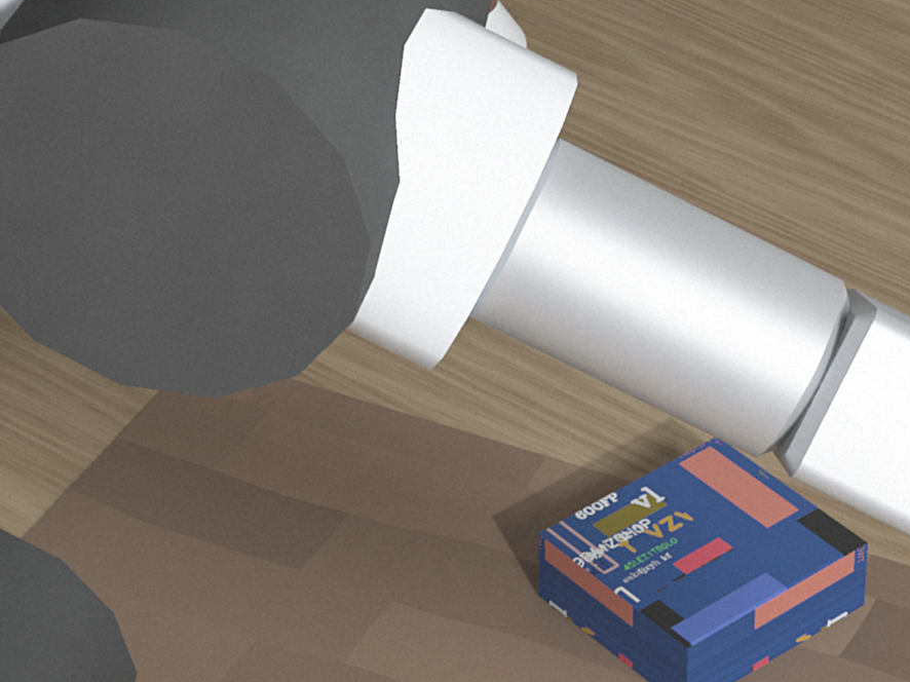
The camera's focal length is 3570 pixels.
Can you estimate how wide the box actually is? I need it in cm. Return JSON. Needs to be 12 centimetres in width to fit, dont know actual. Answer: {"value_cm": 8.6}
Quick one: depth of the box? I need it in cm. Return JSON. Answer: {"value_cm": 115.8}
